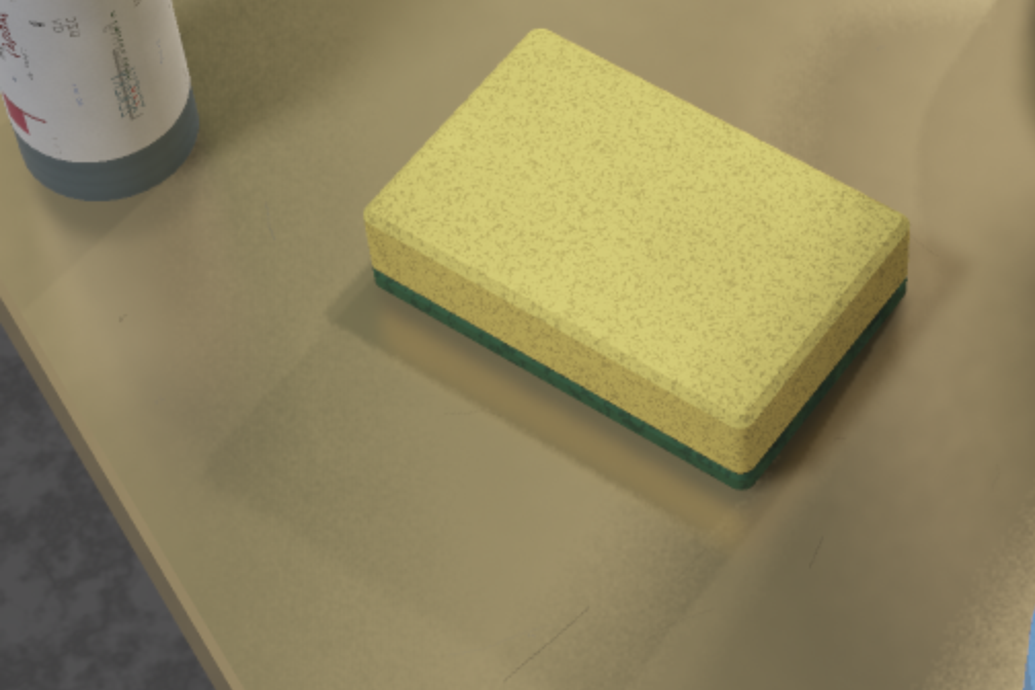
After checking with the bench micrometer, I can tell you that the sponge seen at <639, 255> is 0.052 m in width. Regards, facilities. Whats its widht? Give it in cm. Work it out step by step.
True span ≈ 5.2 cm (from the question)
So the width is 5.2 cm.
